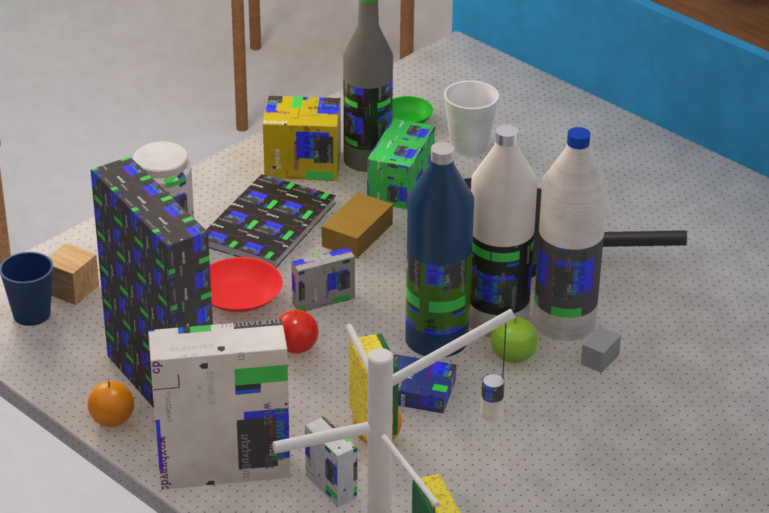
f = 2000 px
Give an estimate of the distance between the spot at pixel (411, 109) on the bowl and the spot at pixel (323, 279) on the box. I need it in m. 0.54
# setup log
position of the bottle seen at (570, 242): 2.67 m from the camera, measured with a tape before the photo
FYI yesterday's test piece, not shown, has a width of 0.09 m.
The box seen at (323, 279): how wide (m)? 0.09
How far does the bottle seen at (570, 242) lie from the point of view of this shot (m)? 2.67
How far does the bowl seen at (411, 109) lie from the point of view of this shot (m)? 3.25
